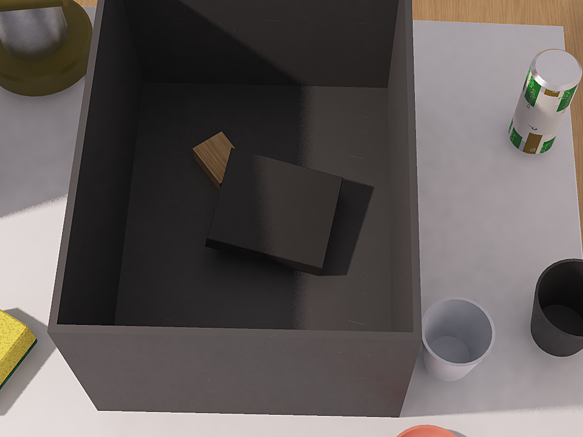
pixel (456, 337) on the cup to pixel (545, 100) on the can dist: 262mm.
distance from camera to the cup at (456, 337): 1025mm.
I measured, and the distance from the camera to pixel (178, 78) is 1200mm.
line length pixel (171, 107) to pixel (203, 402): 376mm.
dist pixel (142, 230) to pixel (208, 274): 93mm.
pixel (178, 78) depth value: 1200mm.
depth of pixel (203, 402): 992mm.
